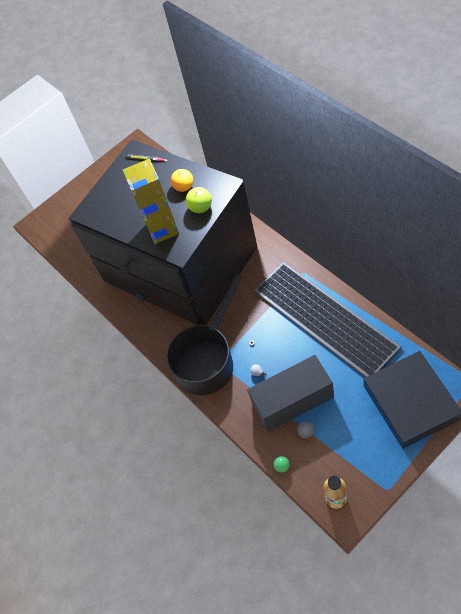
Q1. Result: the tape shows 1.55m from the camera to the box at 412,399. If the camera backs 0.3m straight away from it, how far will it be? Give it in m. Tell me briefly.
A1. That would be 1.85m.

